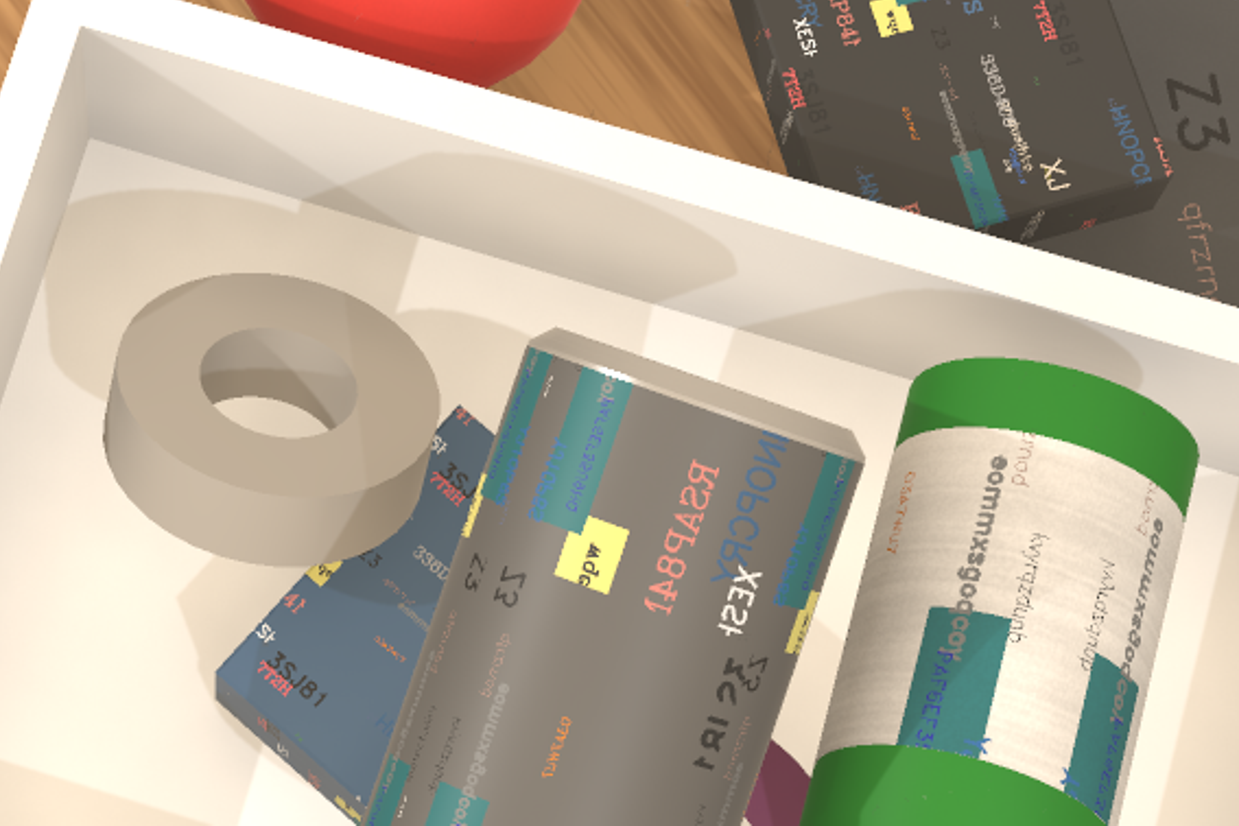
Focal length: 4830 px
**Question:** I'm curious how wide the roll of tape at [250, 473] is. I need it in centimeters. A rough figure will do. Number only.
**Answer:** 6

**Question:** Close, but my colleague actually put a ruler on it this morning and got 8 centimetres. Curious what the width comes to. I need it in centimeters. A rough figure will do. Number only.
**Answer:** 8

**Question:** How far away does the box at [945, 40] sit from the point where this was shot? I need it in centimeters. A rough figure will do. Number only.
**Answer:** 127

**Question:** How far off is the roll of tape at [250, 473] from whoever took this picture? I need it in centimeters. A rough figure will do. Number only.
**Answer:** 118

